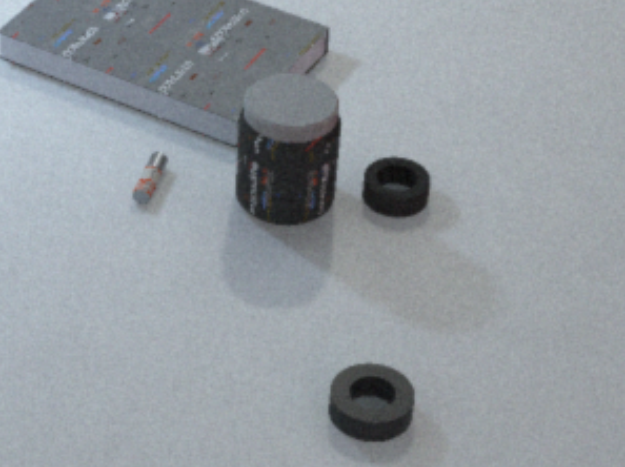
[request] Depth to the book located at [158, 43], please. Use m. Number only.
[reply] 1.79
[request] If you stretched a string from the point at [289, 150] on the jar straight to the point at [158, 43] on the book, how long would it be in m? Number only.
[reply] 0.23
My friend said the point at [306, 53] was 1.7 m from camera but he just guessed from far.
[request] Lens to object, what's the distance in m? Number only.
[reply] 1.8
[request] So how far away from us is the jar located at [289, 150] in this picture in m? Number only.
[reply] 1.61
